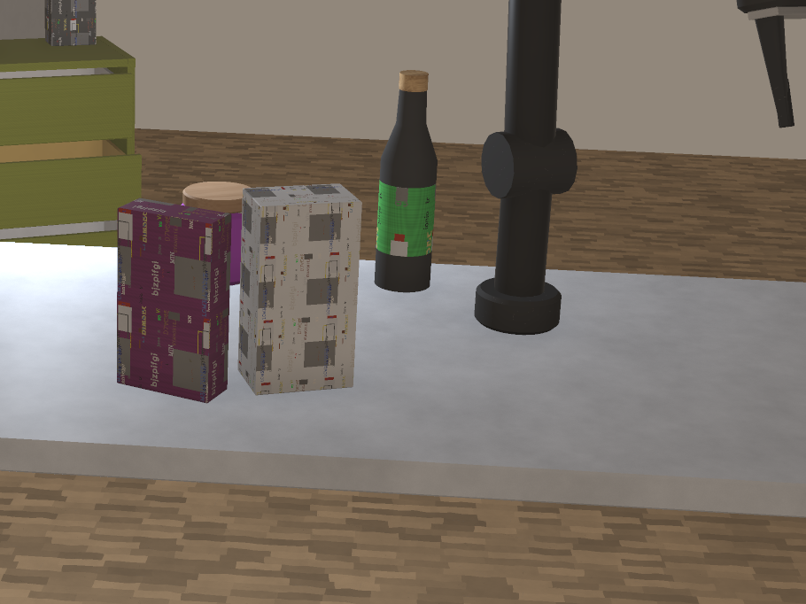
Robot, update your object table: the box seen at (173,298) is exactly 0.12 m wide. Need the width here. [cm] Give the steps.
Actual size = 12.0 cm, as given
Answer: 12.0 cm
